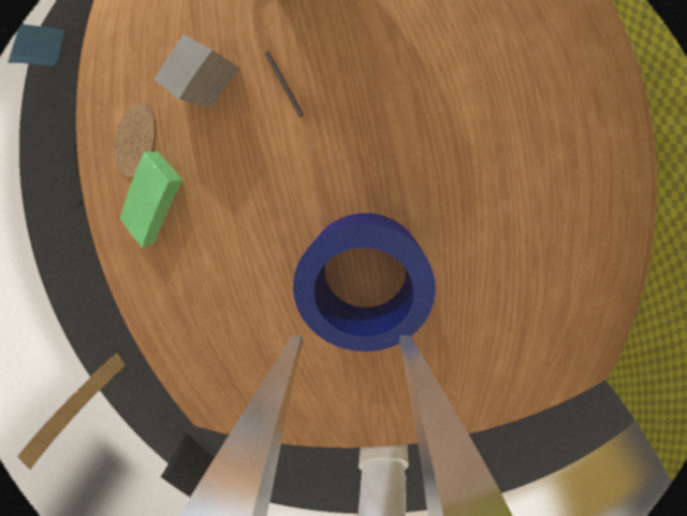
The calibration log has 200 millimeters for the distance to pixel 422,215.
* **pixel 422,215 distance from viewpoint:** 200 millimeters
